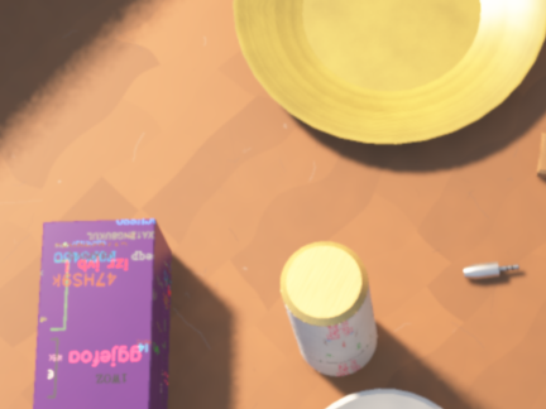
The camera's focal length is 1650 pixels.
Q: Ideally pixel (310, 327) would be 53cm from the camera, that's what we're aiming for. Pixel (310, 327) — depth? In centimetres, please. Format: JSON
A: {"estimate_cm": 99.3}
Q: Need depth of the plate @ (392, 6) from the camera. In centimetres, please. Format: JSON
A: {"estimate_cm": 118.9}
